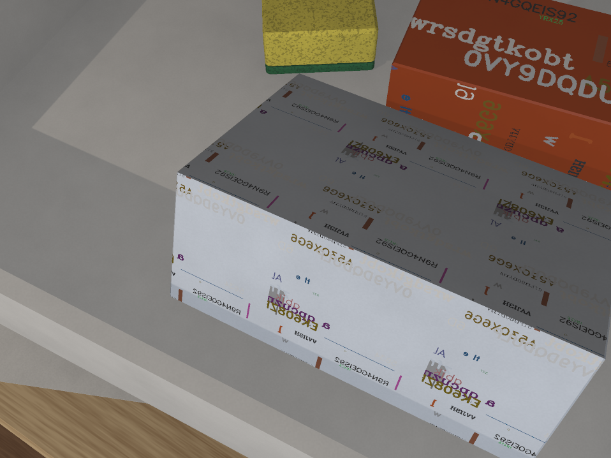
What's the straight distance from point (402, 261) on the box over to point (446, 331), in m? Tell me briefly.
approx 0.029 m
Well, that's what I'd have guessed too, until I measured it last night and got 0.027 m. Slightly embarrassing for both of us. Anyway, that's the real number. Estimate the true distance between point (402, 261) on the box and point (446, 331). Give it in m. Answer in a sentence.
The answer is 0.027 m.
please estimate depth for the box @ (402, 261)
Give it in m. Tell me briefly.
0.211 m from the camera.
